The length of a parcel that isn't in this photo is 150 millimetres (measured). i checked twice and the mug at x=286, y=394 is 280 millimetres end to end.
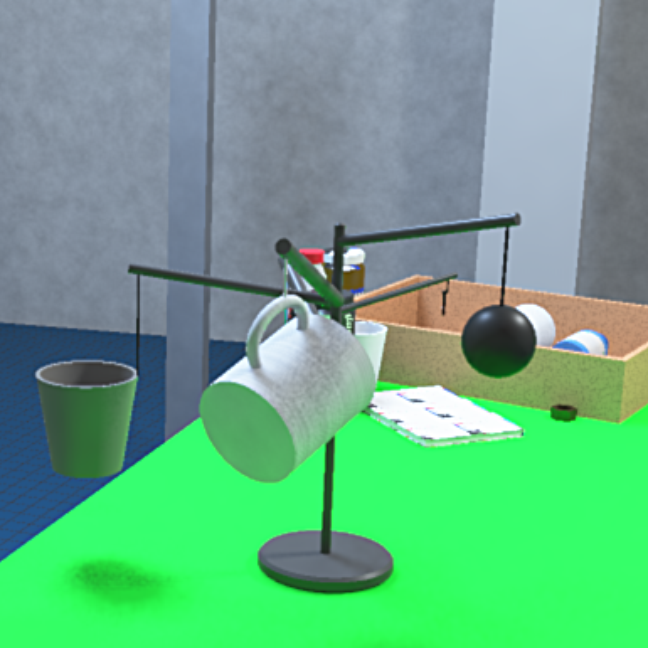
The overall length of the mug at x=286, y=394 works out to 280 millimetres.
